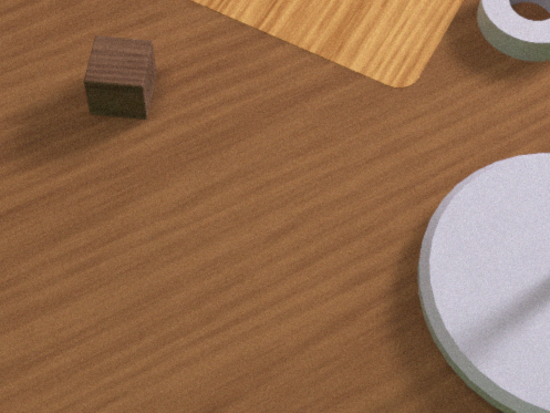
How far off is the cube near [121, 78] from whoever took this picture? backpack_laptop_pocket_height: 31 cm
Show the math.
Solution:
Real size ≈ 4.1 cm
Opposite edges: (86, 74), (154, 80)
Size in the image = sqrt((154 - 86)^2 + (80 - 74)^2) = 68 px
Focal length ≈ 1140 px
Depth = focal length * real size / size in the image = 1140 * 4.1 / 68 = 68.7 cm
